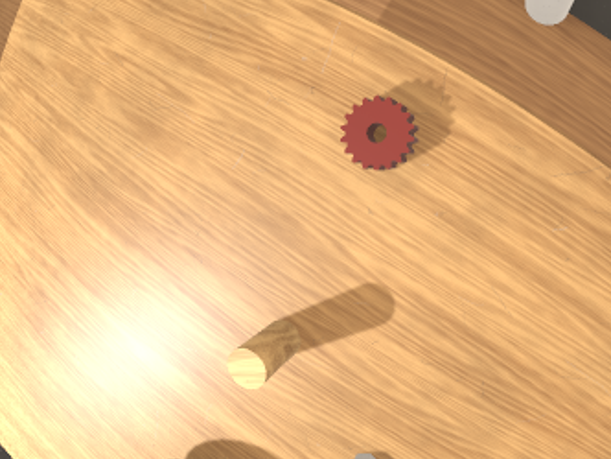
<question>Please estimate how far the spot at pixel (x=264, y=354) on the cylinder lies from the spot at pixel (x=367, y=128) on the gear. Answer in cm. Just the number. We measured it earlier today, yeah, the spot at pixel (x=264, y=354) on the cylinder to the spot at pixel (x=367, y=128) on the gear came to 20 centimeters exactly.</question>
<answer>20</answer>
